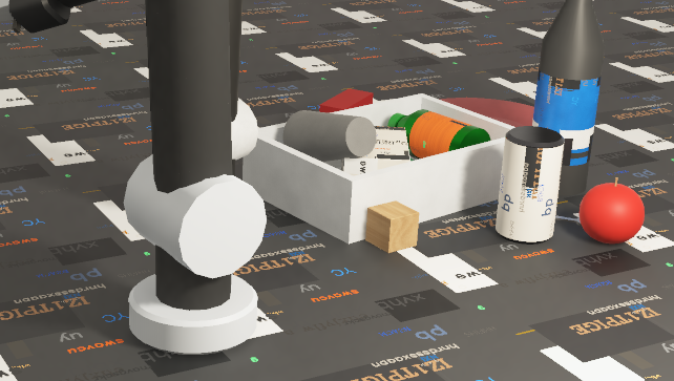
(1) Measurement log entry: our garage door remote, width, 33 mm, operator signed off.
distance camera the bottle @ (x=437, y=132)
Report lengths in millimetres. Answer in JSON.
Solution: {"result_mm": 1561}
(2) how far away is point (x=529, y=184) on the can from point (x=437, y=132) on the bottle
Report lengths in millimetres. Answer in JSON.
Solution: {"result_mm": 190}
